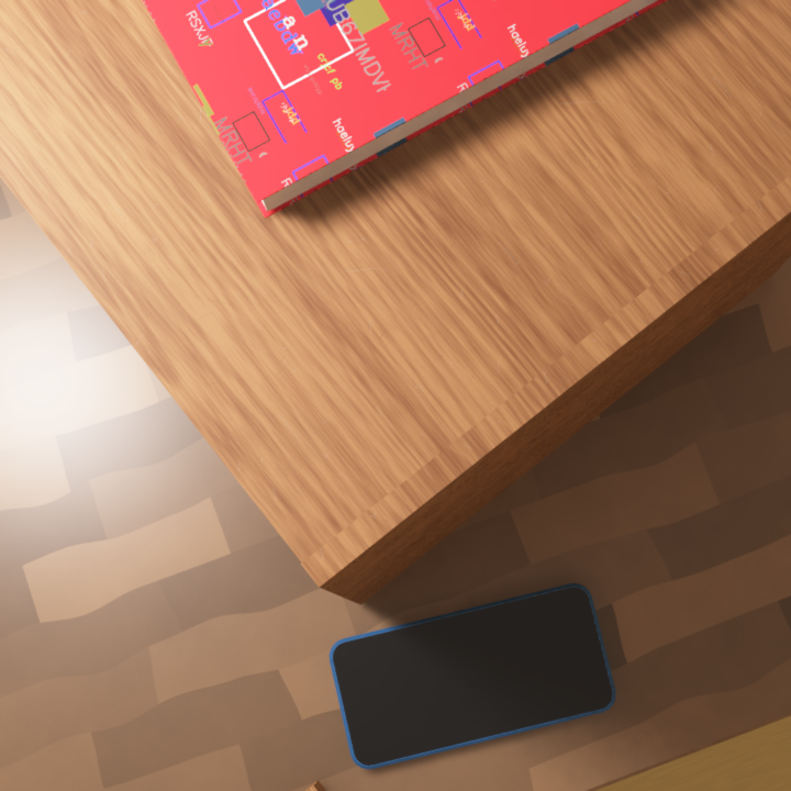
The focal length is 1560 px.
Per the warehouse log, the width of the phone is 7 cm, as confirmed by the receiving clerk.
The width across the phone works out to 7 cm.
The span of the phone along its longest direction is 14.4 cm.
